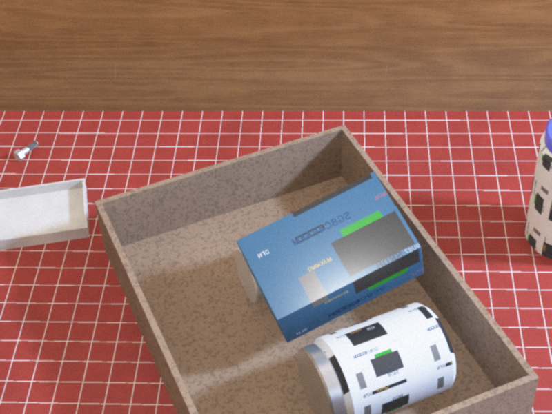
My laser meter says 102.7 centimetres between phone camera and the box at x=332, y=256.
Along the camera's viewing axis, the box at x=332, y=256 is 102.7 centimetres out.
